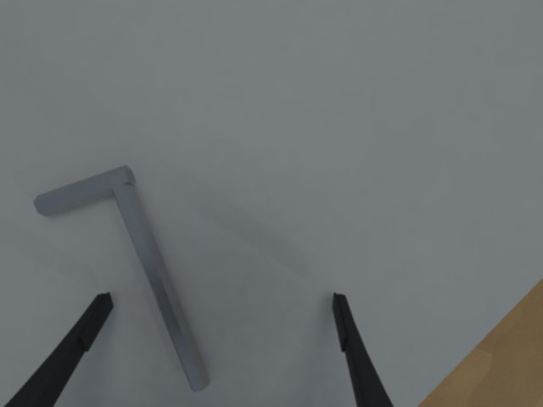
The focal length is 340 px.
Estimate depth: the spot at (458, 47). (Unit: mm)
Around 115 millimetres.

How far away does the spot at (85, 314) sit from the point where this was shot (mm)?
Around 105 millimetres.

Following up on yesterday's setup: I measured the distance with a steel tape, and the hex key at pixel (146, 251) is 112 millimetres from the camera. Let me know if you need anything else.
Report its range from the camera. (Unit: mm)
112 millimetres.

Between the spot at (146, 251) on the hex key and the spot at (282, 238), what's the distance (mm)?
Around 46 millimetres.

